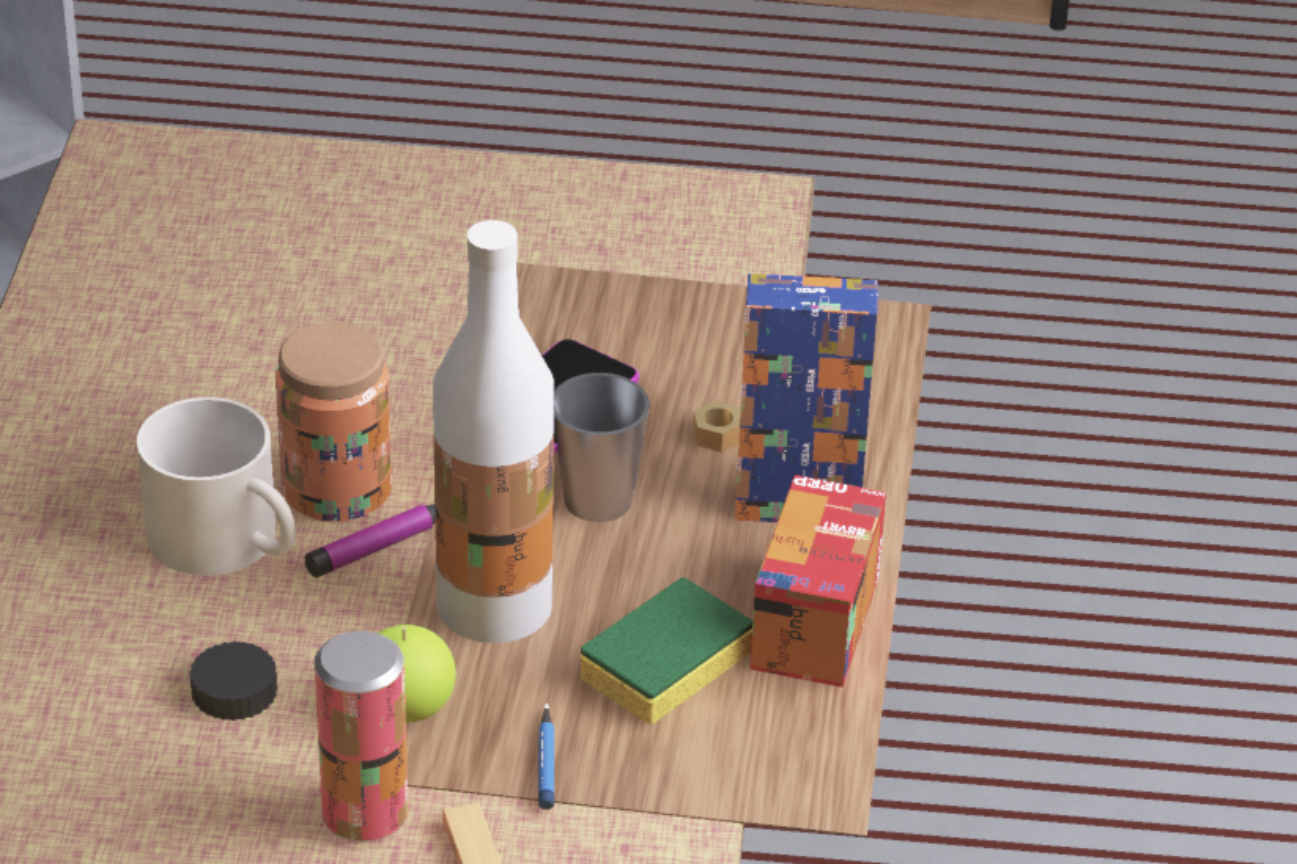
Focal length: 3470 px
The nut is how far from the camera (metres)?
2.42
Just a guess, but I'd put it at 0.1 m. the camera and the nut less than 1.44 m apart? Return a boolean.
false
